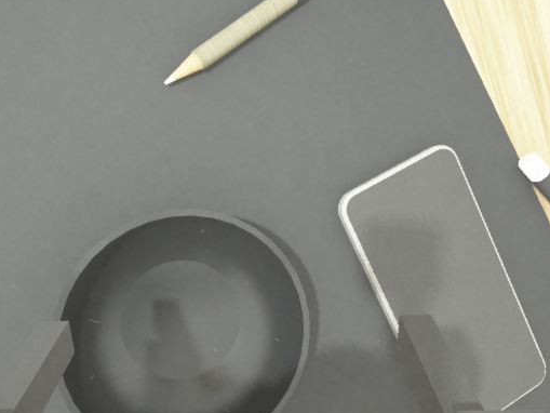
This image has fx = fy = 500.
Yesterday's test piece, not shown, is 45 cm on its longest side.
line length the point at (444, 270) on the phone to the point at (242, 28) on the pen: 17.2 cm
